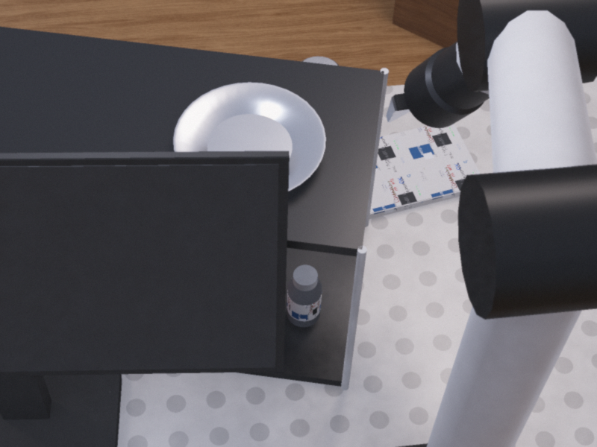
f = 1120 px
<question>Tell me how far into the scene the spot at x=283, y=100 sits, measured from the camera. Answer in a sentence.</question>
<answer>The spot at x=283, y=100 sits about 48.6 inches away.</answer>
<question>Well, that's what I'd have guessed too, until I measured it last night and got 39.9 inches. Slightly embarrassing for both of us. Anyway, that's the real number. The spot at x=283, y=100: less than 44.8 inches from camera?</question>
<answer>yes</answer>
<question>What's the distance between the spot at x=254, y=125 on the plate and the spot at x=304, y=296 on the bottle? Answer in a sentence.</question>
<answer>It comes to 8 inches.</answer>
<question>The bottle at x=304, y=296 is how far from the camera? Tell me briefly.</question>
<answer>44 inches from the camera.</answer>
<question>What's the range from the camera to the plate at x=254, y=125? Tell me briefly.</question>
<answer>39.6 inches from the camera.</answer>
